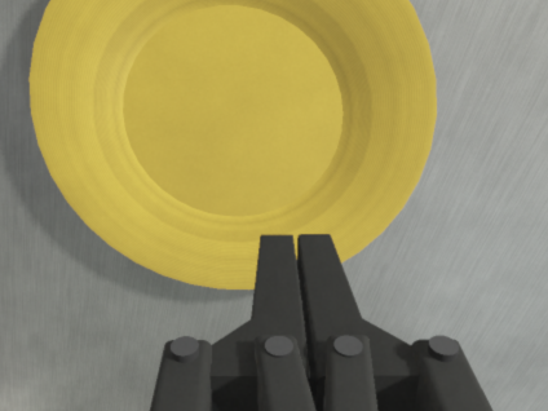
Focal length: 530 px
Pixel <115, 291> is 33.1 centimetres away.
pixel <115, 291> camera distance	33.1 centimetres
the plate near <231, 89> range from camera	26.2 centimetres
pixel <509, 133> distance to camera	27.6 centimetres
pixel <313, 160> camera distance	28 centimetres
